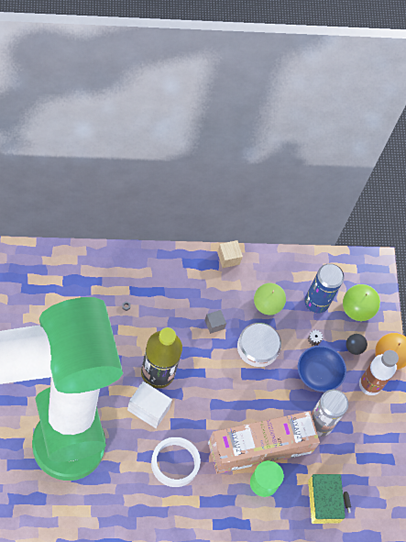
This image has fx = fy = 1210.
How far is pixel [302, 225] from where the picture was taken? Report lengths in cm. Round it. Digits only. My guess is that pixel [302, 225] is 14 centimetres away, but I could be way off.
306
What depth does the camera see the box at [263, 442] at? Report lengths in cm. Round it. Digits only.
229
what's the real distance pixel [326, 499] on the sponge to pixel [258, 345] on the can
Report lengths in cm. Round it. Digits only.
33
